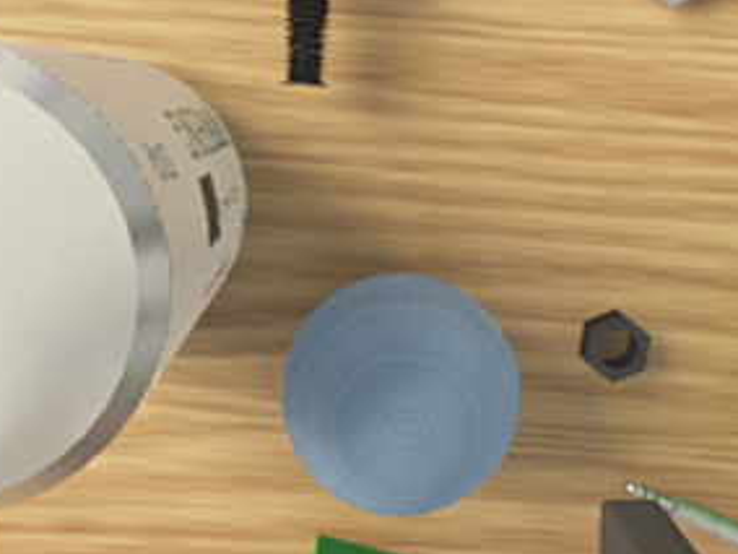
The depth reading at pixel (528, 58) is 240 mm.
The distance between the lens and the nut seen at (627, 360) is 251 mm.
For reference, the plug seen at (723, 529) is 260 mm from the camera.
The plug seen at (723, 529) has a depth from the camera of 260 mm.
